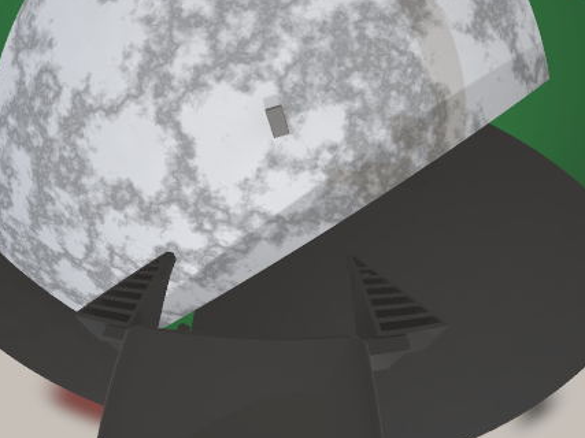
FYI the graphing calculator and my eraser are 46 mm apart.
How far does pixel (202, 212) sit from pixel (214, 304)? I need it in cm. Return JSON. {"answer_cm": 83.9}
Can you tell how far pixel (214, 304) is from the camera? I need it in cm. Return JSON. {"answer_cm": 111.1}
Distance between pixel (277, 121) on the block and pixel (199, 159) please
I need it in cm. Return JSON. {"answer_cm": 14.3}
